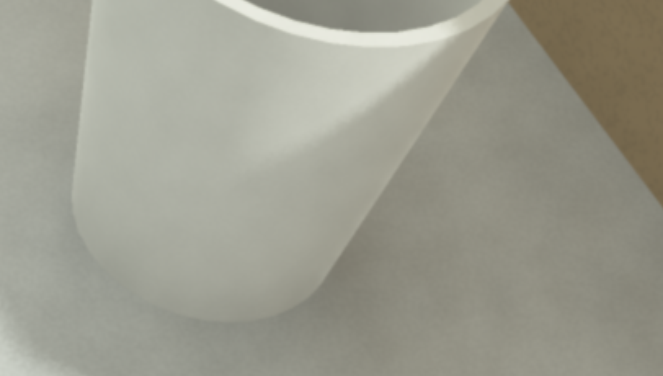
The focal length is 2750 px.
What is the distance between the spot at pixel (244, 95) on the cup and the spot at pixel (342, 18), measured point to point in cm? 6.5 centimeters
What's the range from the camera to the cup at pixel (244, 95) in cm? 43.9 centimeters or so.
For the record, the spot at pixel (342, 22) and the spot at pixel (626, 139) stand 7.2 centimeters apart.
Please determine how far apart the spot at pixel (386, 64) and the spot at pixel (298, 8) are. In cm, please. It comes to 6.8 centimeters.
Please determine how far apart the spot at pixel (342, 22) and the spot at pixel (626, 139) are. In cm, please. 7.2 centimeters
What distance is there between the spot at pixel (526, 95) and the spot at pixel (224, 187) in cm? 10.5 centimeters
